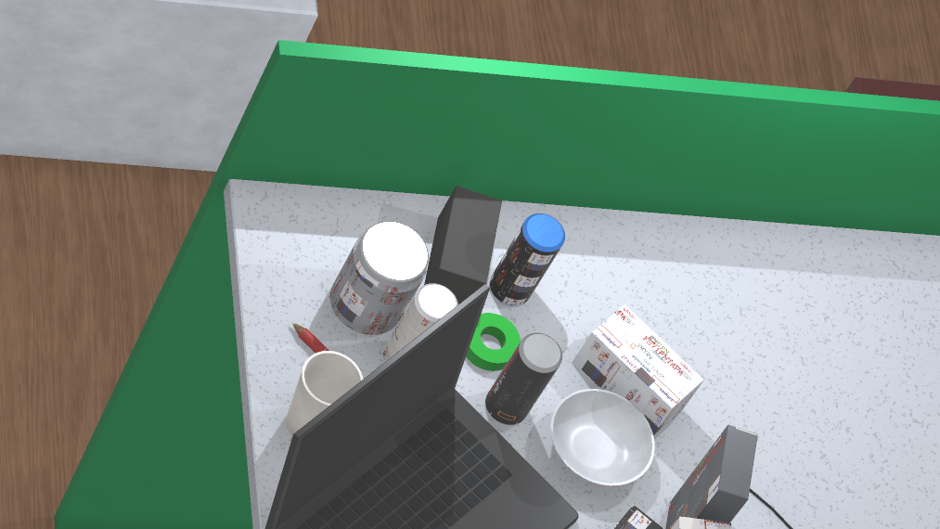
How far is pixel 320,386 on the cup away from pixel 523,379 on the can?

Straight line: 0.23 m.

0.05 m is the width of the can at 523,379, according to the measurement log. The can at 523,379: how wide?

The stated value is 0.05 m.

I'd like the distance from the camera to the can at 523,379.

The camera is 4.32 m from the can at 523,379.

